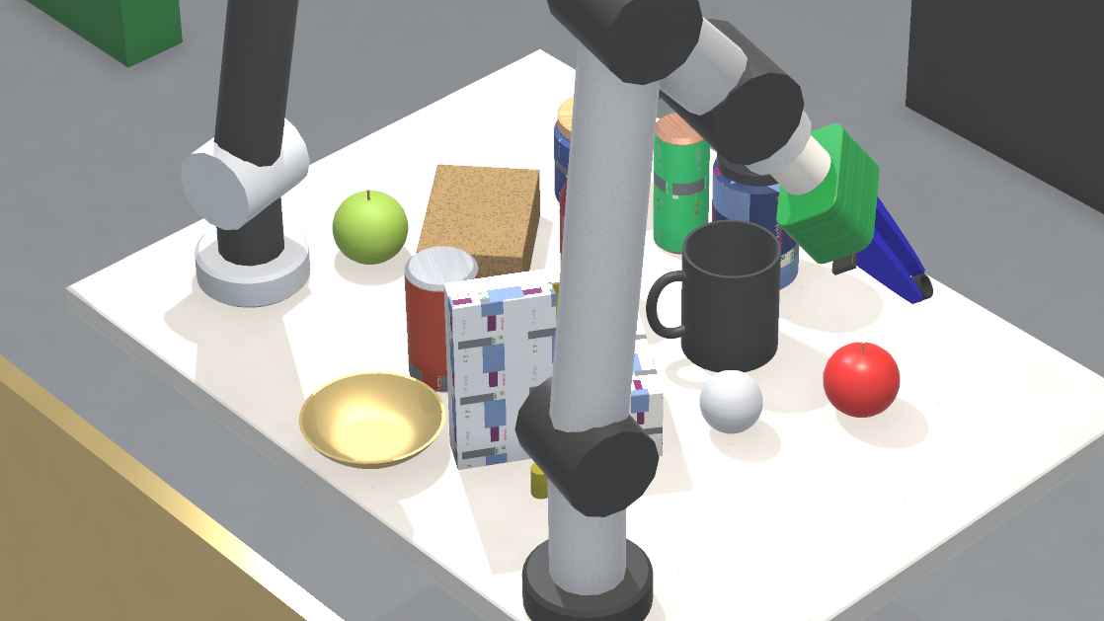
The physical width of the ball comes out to 0.06 metres.
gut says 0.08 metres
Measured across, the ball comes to 0.06 metres.
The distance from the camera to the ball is 2.93 metres.
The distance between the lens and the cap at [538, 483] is 2.88 metres.
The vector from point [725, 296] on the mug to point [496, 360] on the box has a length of 0.24 metres.
